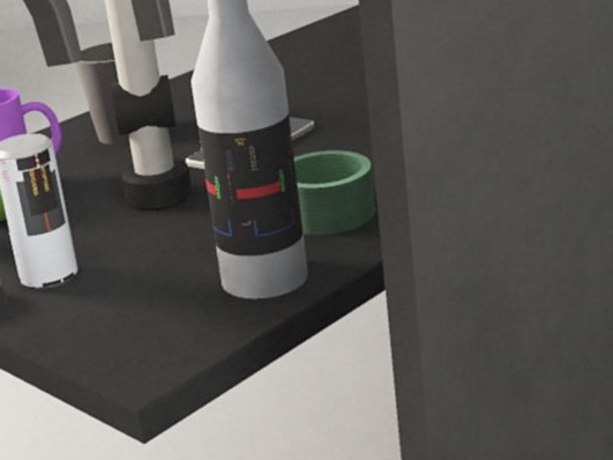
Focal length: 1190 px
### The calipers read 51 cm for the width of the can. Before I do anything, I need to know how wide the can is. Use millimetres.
Roughly 51 mm. The 51 cm figure must have the wrong number or unit.

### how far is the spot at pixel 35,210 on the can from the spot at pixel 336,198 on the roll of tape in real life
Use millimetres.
approx 274 mm

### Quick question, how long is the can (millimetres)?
Around 140 mm long.

